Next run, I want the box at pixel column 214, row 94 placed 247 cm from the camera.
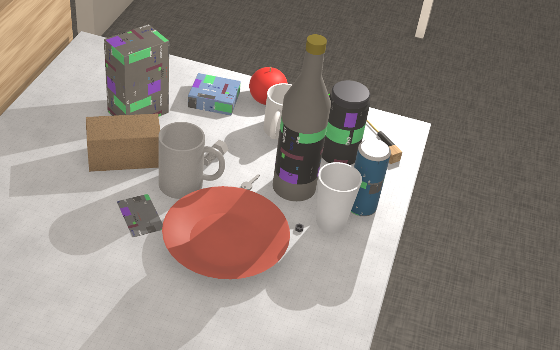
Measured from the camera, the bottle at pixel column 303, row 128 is 127 cm away.
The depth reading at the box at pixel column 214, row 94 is 153 cm.
